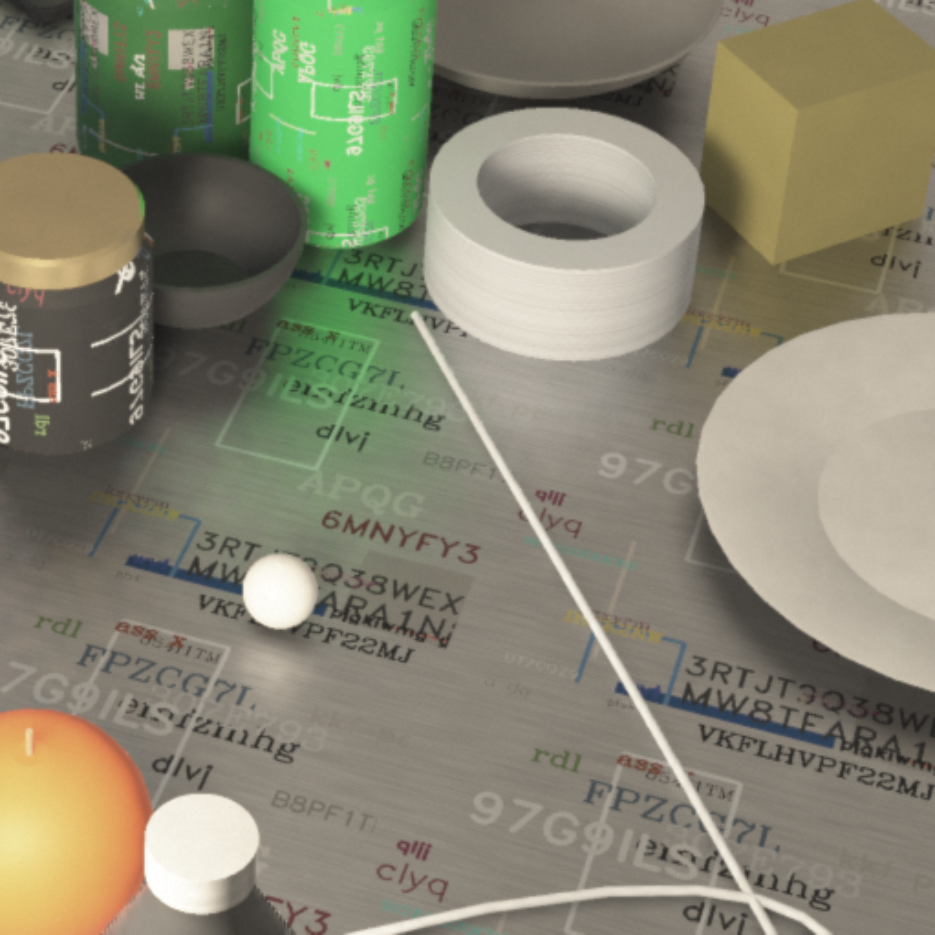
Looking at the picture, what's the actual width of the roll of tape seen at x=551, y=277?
My estimate is 0.11 m.
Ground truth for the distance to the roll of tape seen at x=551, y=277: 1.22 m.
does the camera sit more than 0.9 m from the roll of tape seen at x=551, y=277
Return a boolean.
true
